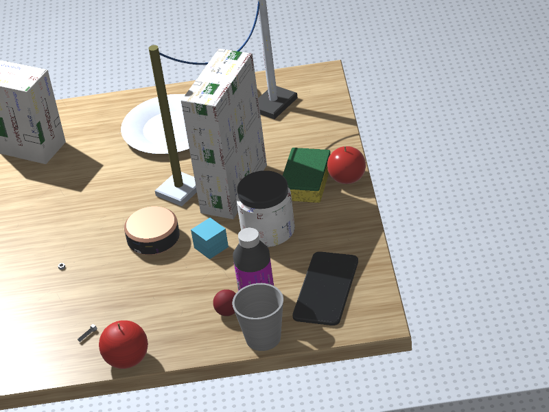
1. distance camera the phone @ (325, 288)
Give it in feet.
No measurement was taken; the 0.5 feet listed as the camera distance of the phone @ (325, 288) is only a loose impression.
Approximately 6.7 feet.
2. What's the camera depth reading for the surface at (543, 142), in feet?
Close to 11.2 feet.
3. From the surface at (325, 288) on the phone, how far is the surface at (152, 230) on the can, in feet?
I'd say 1 foot.
